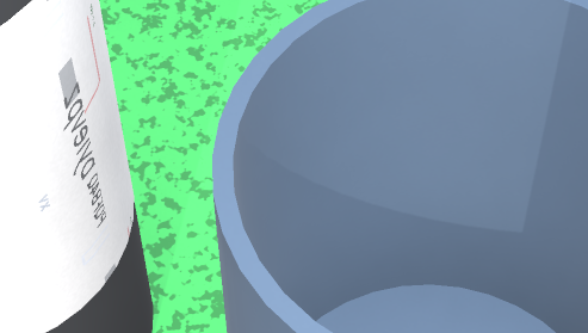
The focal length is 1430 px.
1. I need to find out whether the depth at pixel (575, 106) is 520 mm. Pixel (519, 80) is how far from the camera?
About 240 mm.
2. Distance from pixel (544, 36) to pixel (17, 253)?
About 91 mm.
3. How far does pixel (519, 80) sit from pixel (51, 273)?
About 85 mm.
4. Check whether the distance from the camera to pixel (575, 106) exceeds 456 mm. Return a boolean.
False
